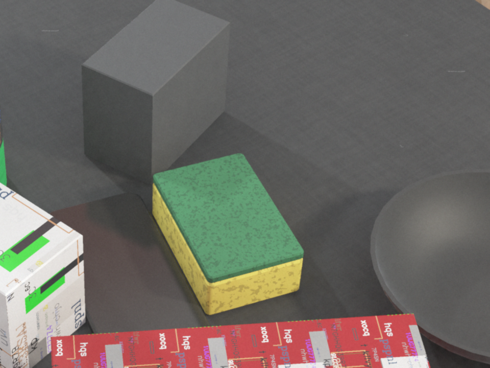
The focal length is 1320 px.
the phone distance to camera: 83.9 centimetres.
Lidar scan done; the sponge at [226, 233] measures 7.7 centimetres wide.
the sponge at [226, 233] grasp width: 7.7 centimetres.
